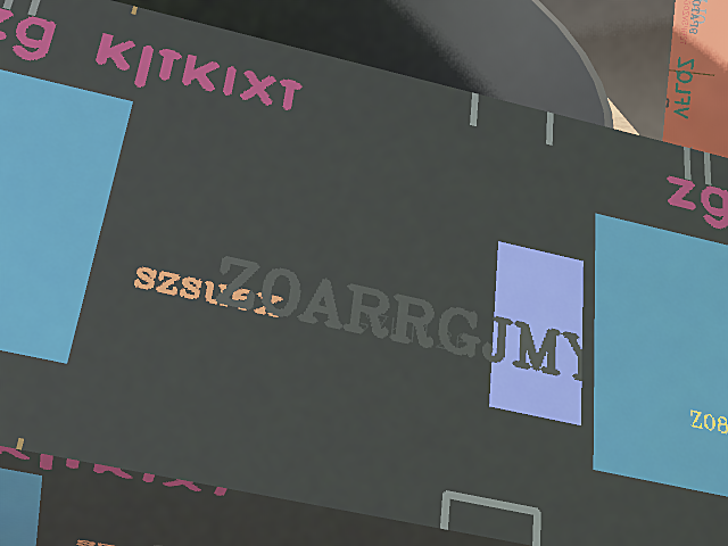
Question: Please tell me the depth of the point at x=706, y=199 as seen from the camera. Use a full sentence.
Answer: The scene depth at the point at x=706, y=199 is 237mm.

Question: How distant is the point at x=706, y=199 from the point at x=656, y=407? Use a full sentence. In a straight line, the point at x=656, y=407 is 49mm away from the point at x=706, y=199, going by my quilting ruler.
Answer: The distance from the point at x=656, y=407 to the point at x=706, y=199 is 49mm.

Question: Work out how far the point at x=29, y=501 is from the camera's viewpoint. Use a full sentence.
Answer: The depth of the point at x=29, y=501 is 201mm.

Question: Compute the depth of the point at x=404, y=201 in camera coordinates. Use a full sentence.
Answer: The depth of the point at x=404, y=201 is 219mm.

